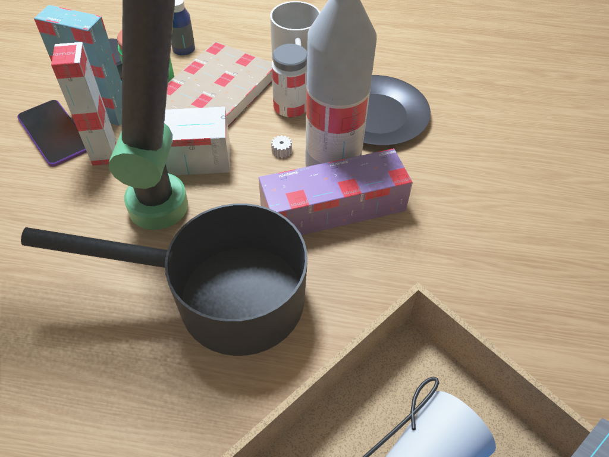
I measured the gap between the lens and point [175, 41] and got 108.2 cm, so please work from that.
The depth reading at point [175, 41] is 108.2 cm.
